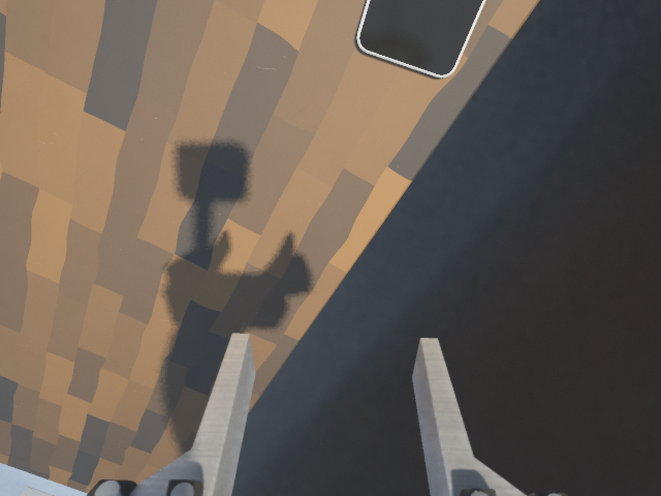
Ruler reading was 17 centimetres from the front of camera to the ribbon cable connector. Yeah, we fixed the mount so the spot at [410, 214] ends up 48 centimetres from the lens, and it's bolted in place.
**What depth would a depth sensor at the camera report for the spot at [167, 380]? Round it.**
49 centimetres

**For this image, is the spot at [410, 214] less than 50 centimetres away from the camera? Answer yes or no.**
yes

